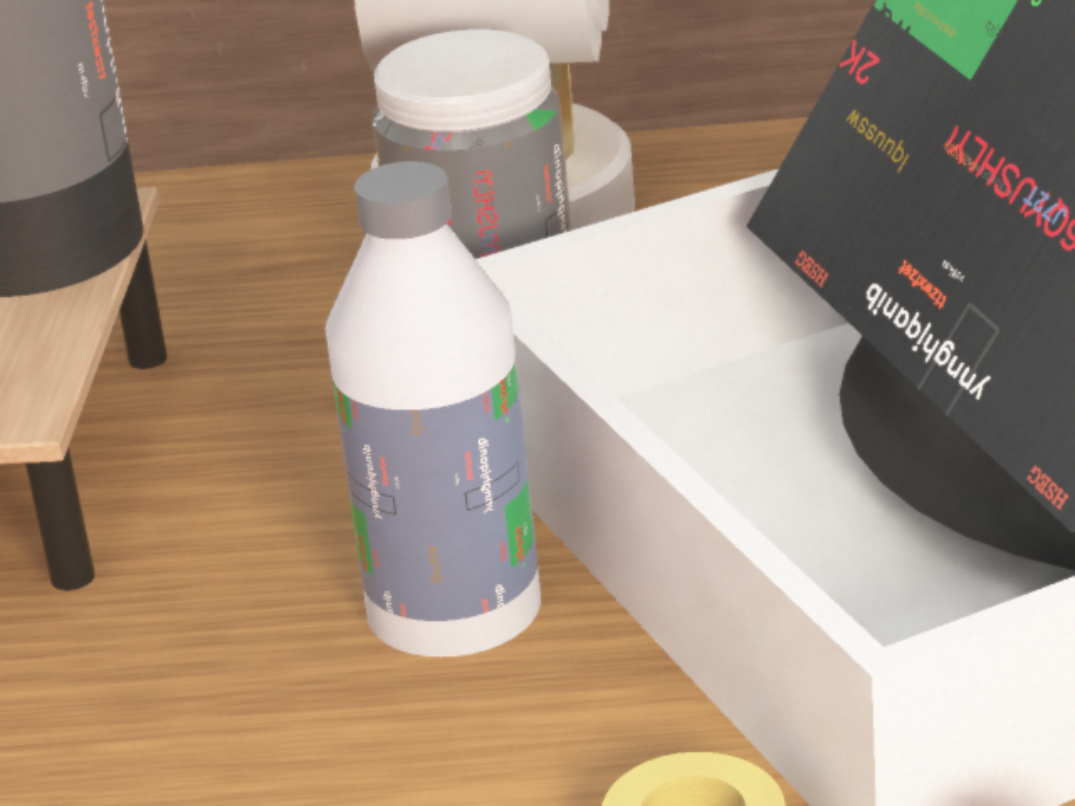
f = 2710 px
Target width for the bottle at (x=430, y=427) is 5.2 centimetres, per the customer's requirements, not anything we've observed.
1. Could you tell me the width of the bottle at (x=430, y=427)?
6.1 centimetres
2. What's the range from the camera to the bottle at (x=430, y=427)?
88.2 centimetres
